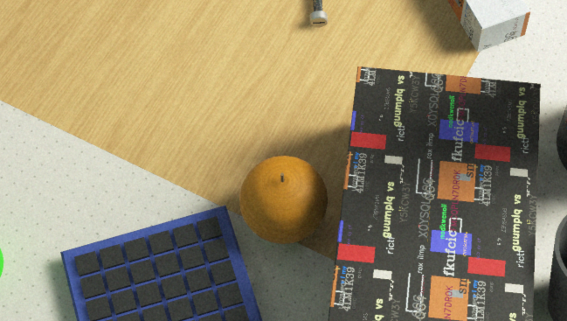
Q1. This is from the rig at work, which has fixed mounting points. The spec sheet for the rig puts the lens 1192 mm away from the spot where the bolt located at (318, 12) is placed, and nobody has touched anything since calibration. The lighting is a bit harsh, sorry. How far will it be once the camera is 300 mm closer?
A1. 892 mm

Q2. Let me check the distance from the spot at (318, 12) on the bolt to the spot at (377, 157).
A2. 218 mm

